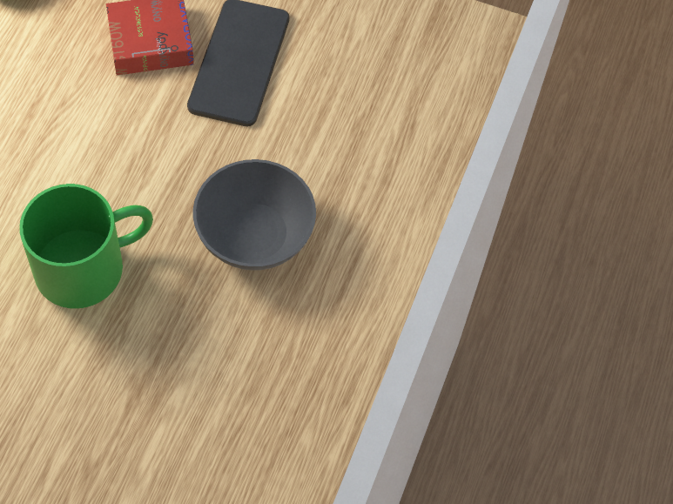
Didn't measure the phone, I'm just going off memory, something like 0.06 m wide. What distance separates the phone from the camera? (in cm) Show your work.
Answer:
Real span ≈ 7.4 cm
Endpoints: (206, 51), (272, 73)
Span in pixels = sqrt((272 - 206)^2 + (73 - 51)^2) = 70 px
Focal length ≈ 1310 px
Depth = focal length * real span / span in pixels = 1310 * 7.4 / 70 = 138.5 cm
